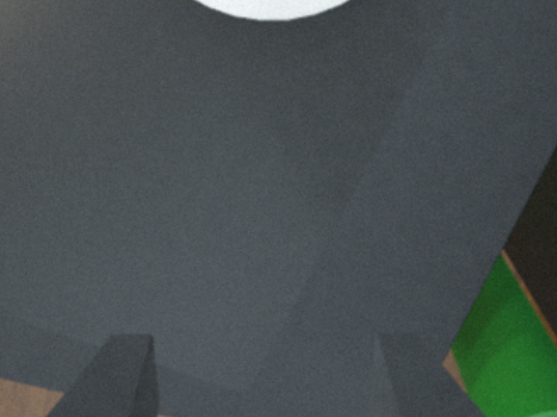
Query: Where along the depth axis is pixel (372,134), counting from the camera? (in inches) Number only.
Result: 16.7
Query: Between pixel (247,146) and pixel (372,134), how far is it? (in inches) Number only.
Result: 3.2
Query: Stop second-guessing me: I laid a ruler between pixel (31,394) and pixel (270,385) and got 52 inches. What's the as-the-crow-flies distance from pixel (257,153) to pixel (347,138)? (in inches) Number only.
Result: 2.2
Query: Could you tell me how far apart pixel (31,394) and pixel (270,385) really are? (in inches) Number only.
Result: 52
